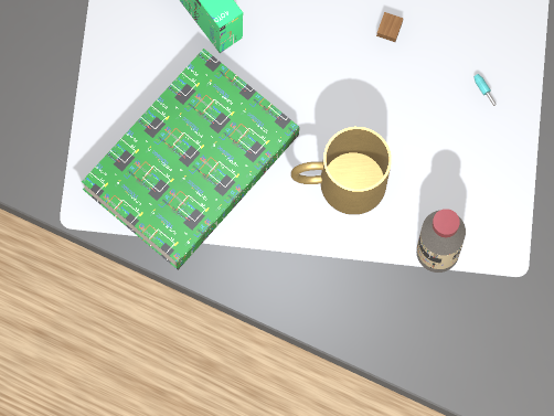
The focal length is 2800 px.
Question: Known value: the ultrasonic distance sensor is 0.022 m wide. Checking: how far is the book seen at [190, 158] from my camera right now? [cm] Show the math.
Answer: Physical size: about 15.4 cm
Endpoints: (142, 114), (239, 201)
Size in the image = sqrt((239 - 142)^2 + (201 - 114)^2) = 130 px
Distance = focal length * physical size / size in the image = 2800 * 15.4 / 130 = 331.7 cm
